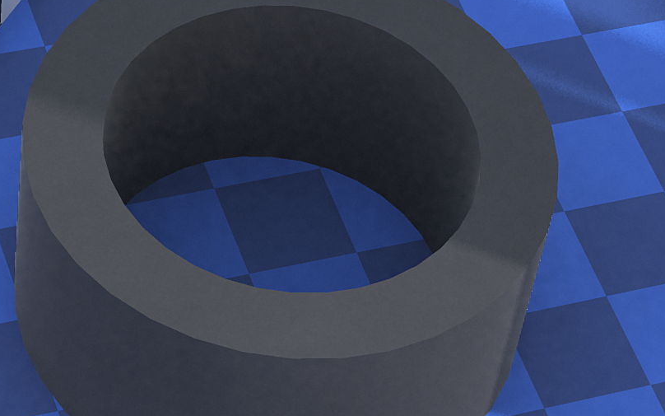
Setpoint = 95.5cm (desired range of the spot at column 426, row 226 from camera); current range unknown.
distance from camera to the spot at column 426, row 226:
63.1cm.
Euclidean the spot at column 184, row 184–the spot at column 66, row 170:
6.7cm.
